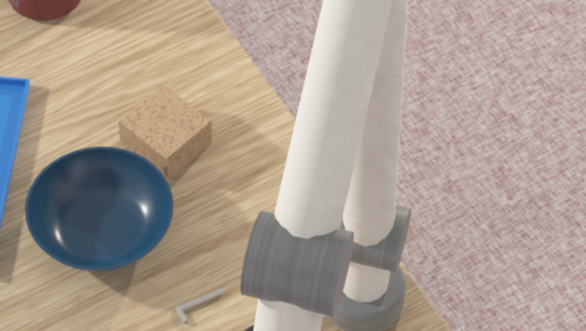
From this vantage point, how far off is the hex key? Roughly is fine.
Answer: 2 meters
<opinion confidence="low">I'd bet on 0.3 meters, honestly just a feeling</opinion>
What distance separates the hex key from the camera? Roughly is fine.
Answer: 2 meters
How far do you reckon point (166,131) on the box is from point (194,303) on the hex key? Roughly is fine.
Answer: 0.2 meters
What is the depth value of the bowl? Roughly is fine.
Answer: 2.1 meters
